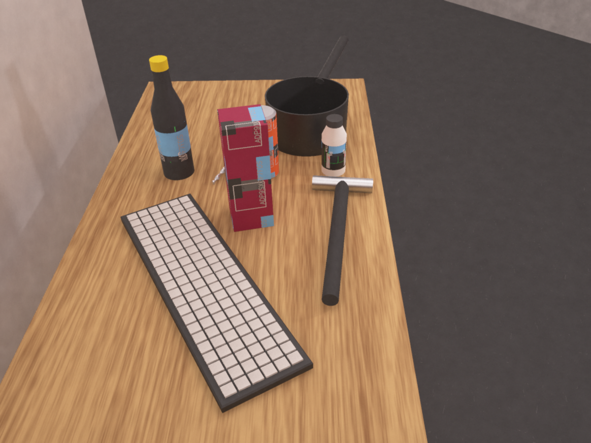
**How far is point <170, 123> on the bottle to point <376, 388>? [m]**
0.582

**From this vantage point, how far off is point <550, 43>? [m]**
3.435

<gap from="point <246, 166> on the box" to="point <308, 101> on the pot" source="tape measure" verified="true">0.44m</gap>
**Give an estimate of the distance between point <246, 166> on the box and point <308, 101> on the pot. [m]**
0.44

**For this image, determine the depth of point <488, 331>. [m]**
1.861

